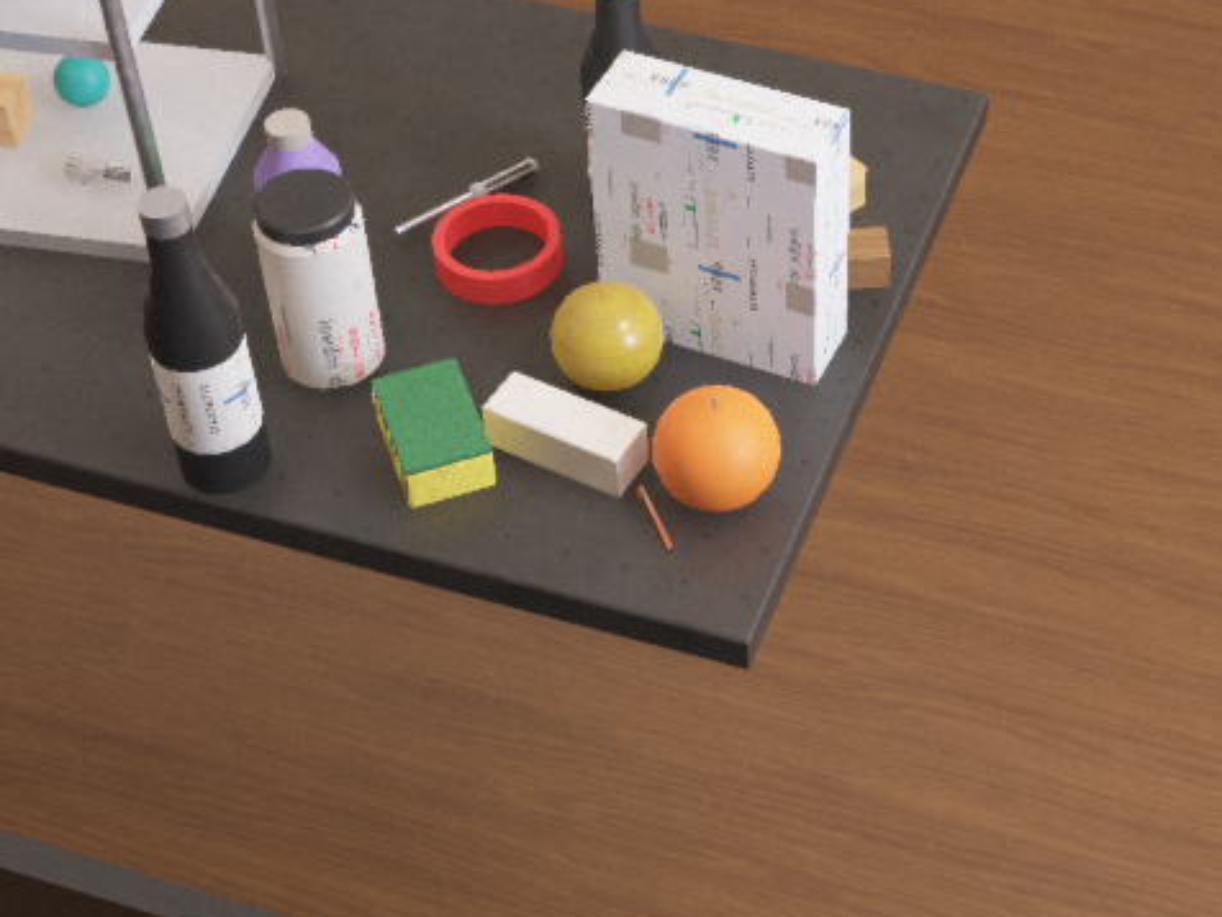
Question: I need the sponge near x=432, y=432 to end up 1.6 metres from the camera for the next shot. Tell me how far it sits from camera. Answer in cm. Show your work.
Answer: Actual size ≈ 6.2 cm
Edges: (389, 446), (479, 416)
Size in pixels = √((479 − 389)² + (446 − 416)²) = 95 px
Focal length ≈ 2380 px
Depth = focal length × actual size / size in pixels = 2380 × 6.2 / 95 = 155.3 cm
